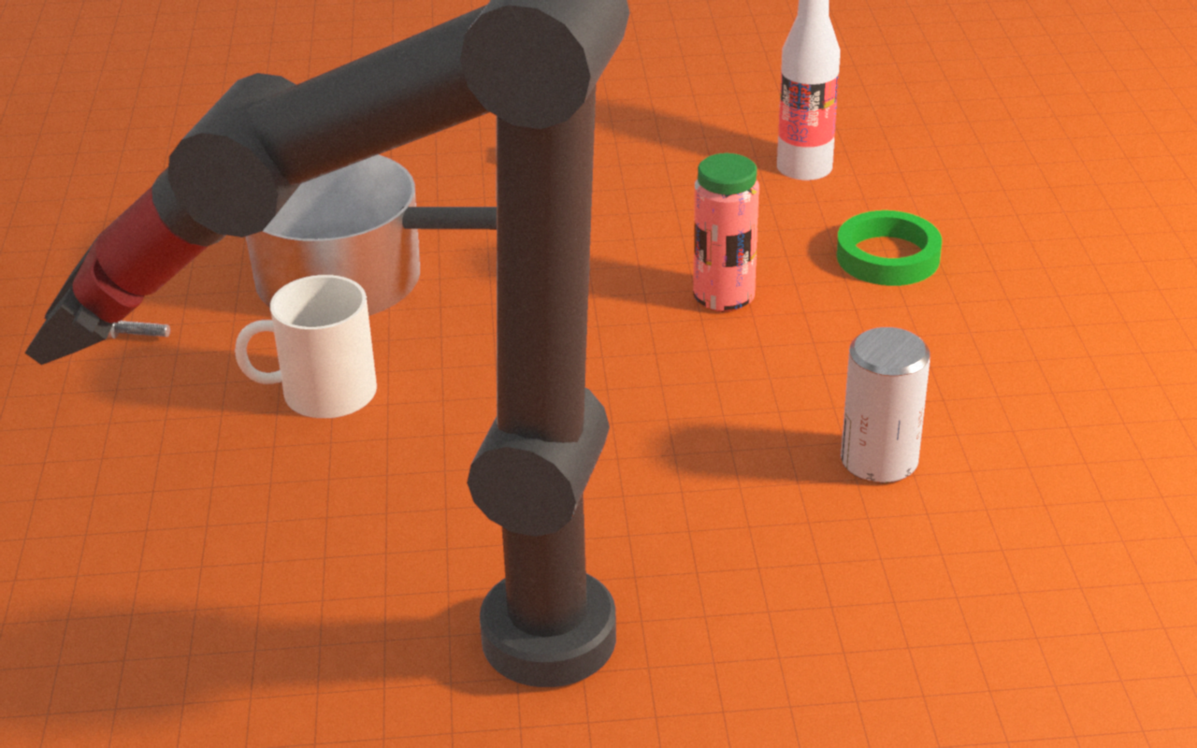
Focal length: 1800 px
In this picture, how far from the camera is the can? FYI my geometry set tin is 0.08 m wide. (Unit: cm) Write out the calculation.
True size ≈ 6.4 cm
Edge pixels: (845, 401), (923, 408)
Apparent size = sqrt((923 - 845)^2 + (408 - 401)^2) = 78 px
Distance from the camera = focal length * true size / apparent size = 1800 * 6.4 / 78 = 147.7 cm
